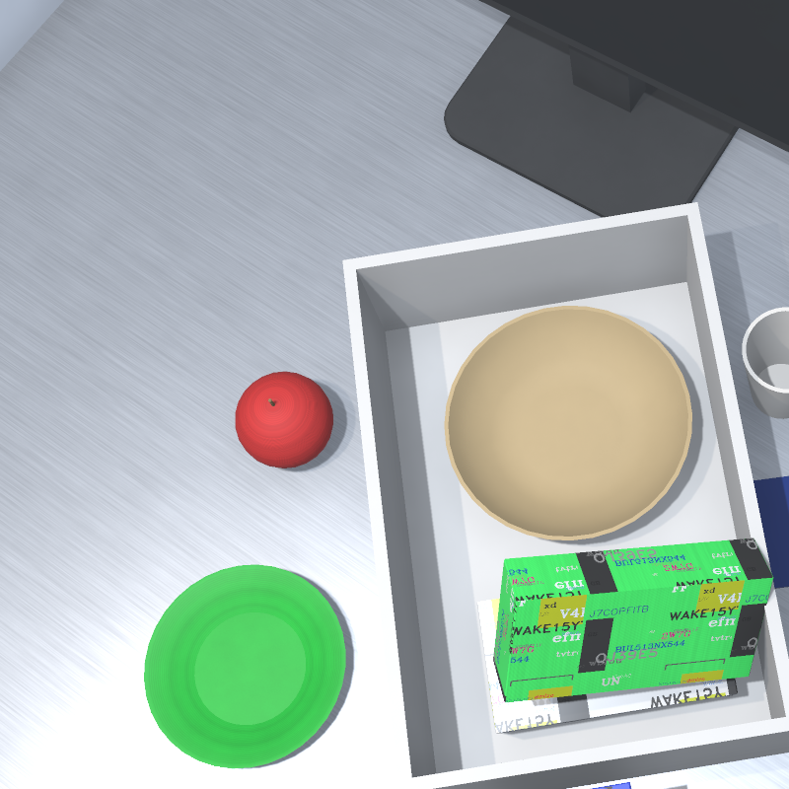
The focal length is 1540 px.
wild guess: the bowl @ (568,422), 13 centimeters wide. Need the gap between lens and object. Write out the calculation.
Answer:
True size ≈ 18.5 cm
Endpoints: (457, 478), (678, 367)
Size in pixels = √((678 - 457)² + (478 - 367)²) = 247 px
Depth = focal length · true size / size in pixels = 1540 · 18.5 / 247 = 115.3 cm
